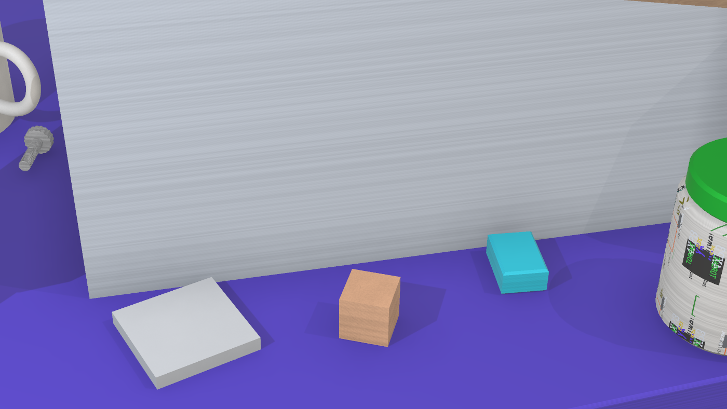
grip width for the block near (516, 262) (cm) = 3.2
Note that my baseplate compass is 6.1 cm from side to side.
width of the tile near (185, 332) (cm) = 6.4
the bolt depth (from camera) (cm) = 80.1
